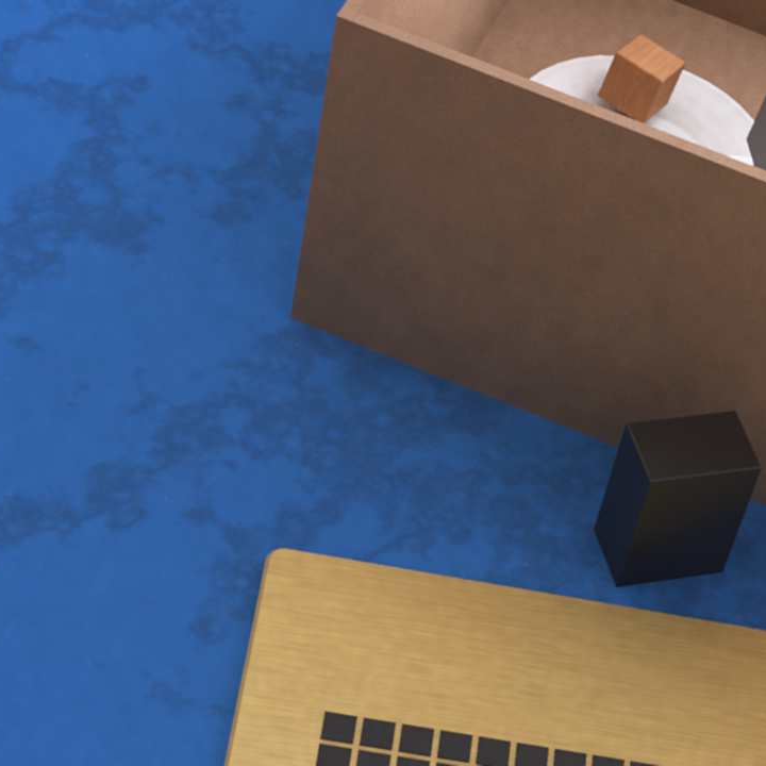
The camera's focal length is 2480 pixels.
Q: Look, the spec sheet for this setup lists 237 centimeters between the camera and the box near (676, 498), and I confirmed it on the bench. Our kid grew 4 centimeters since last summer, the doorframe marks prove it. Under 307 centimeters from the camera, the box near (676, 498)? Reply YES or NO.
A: YES
